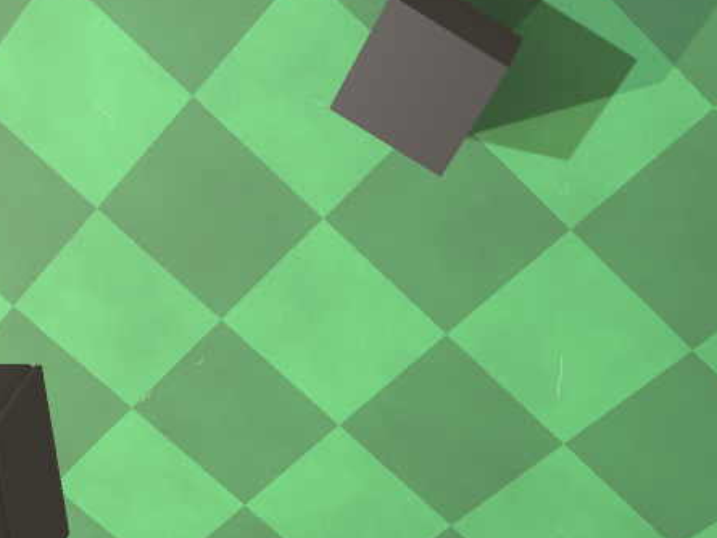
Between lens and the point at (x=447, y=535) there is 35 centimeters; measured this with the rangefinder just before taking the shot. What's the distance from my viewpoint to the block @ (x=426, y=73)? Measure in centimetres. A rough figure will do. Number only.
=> 25
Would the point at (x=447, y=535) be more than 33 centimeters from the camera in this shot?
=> Yes.
